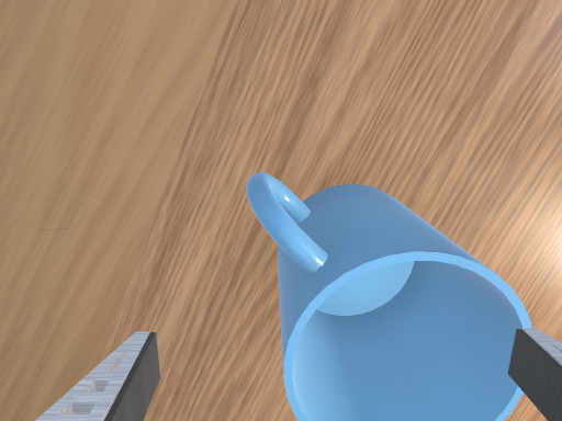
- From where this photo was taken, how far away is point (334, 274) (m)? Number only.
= 0.125
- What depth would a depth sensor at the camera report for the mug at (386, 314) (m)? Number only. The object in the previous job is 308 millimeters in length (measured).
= 0.23
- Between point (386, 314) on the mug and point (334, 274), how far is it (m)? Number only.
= 0.121
